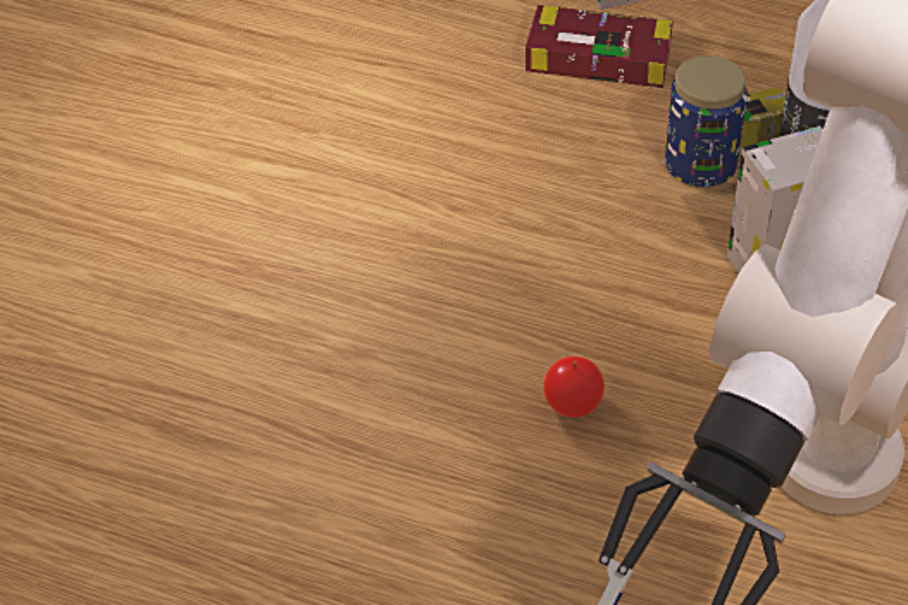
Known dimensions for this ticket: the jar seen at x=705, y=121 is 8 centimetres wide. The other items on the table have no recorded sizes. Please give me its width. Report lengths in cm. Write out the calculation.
True size ~ 8.0 cm (given)
There's nothing to calculate: the width is 8.0 cm.
